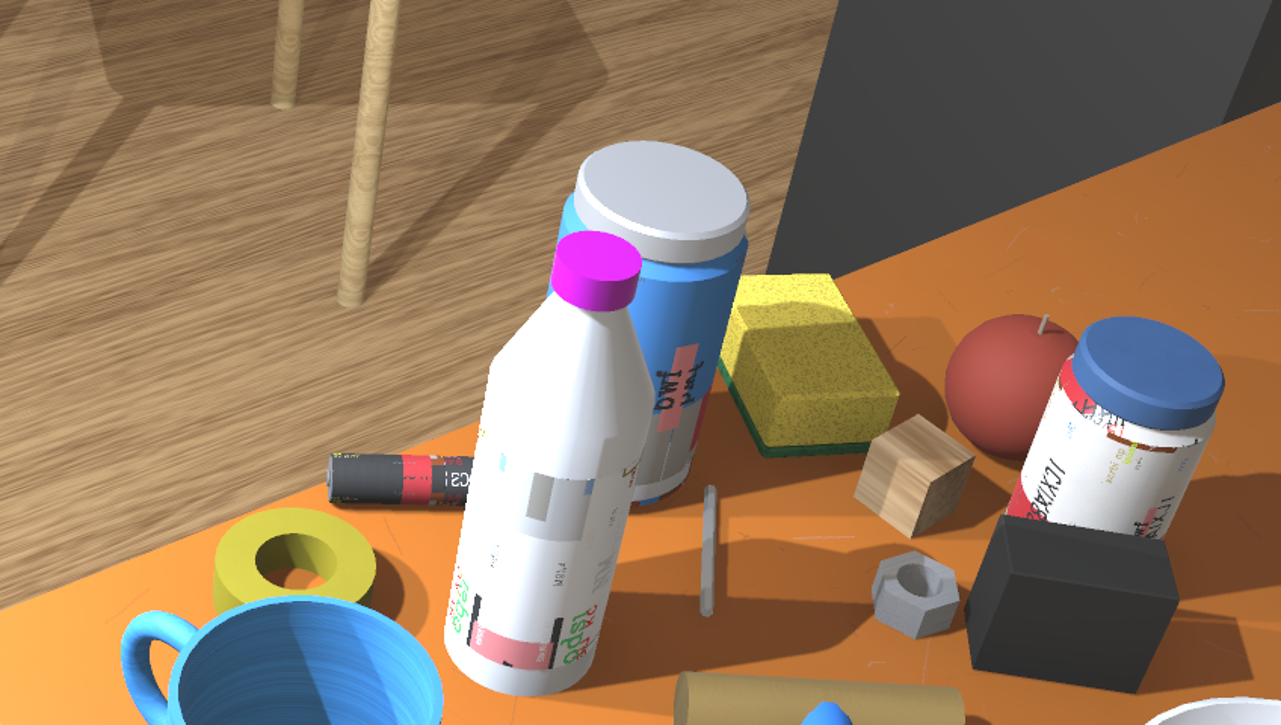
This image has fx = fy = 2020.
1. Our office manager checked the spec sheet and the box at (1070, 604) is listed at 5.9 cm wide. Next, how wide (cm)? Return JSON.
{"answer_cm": 5.9}
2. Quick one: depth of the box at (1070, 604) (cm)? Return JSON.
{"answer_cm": 59}
